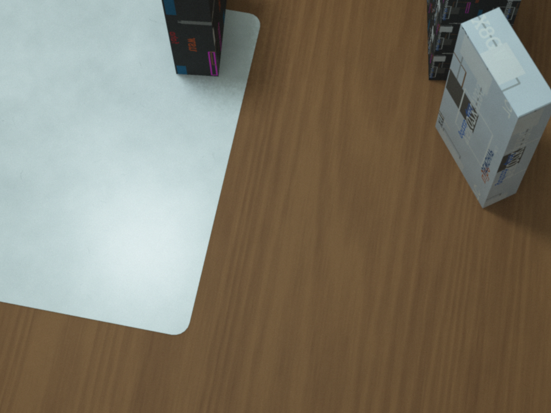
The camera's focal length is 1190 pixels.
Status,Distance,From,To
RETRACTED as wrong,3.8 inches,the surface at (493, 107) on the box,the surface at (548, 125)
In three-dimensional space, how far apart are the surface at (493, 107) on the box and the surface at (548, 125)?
about 7.2 inches
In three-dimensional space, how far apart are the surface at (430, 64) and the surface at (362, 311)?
about 9.6 inches
